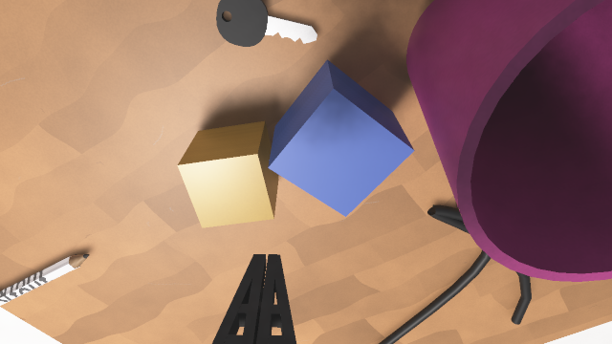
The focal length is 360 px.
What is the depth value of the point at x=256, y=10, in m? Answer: 0.142 metres.
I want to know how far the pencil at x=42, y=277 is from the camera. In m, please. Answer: 0.212 metres.
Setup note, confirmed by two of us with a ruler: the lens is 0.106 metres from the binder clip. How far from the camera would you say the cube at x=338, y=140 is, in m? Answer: 0.132 metres.
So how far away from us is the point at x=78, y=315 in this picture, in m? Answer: 0.242 metres.
